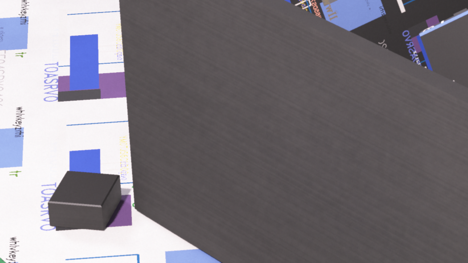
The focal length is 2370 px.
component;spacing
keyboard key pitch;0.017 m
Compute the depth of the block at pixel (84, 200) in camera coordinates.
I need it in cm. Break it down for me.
Real span ≈ 4.0 cm
Edge pixels: (50, 197), (118, 203)
Span in the image = √((118 − 50)² + (203 − 197)²) = 68 px
Distance from the camera = focal length × real span ÷ span in the image = 2370 × 4.0 ÷ 68 = 139.4 cm
